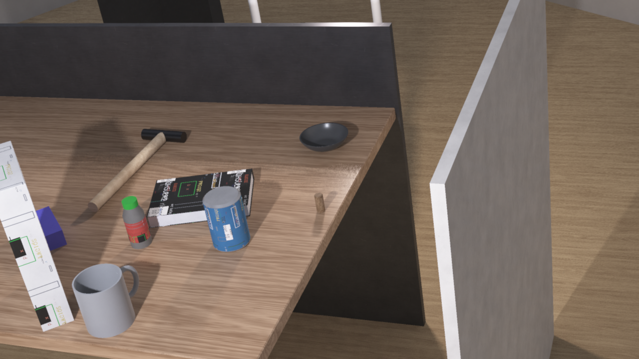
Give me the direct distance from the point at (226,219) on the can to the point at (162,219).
approximately 0.21 m
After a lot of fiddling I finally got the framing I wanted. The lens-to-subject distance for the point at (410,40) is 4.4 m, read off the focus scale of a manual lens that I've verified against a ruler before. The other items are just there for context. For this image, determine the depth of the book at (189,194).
approximately 2.12 m
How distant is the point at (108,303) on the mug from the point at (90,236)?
approximately 0.37 m
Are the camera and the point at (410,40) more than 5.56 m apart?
no
